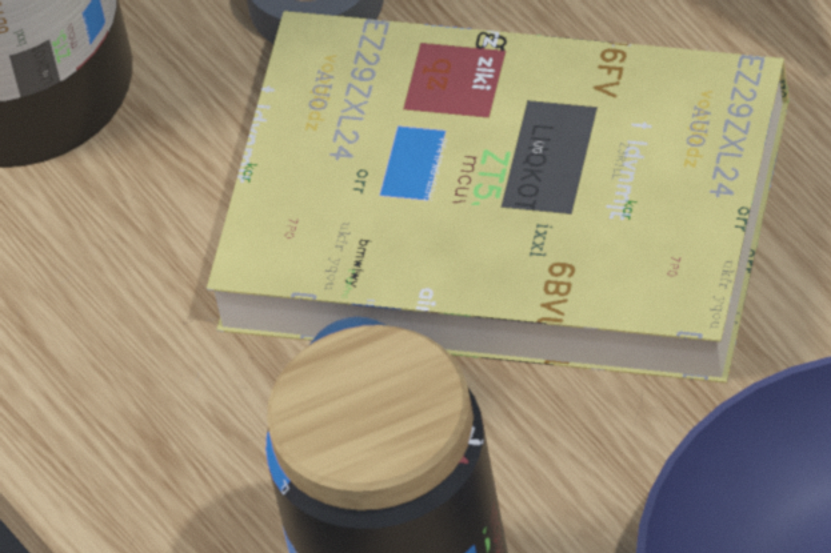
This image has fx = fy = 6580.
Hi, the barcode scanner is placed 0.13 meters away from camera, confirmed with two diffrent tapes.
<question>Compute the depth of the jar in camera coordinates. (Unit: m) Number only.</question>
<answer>2.2</answer>
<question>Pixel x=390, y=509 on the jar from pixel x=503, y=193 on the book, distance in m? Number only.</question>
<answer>0.22</answer>
